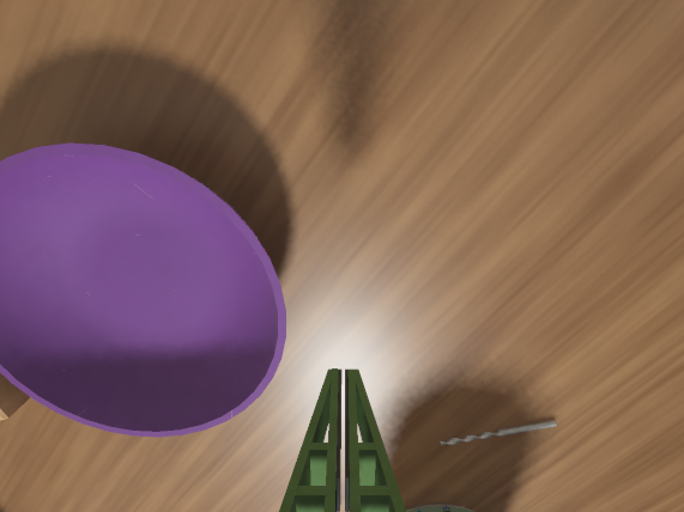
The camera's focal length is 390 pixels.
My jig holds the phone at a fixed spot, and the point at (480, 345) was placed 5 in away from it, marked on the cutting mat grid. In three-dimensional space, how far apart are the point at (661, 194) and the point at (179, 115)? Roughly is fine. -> 5 in
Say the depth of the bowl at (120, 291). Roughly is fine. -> 5 in
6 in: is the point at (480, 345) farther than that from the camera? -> No
